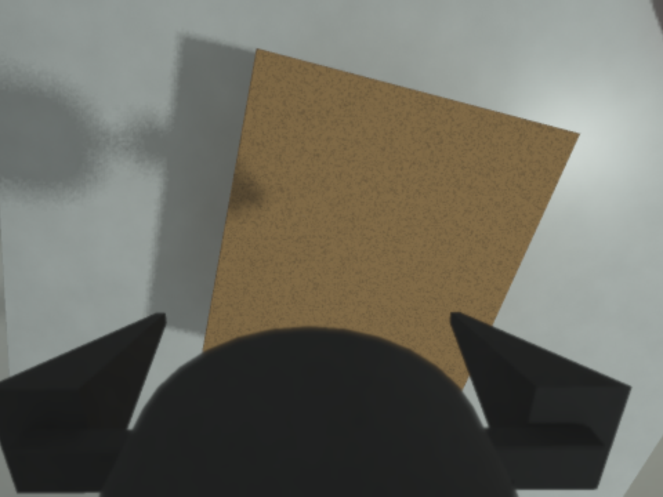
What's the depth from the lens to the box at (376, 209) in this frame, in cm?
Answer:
23.4 centimeters.
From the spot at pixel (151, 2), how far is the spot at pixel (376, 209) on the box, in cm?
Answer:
20.3 centimeters.
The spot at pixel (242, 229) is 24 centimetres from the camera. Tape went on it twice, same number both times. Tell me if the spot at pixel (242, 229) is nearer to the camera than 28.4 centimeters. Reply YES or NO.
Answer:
YES.
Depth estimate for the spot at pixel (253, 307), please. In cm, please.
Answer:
25.7 centimeters.
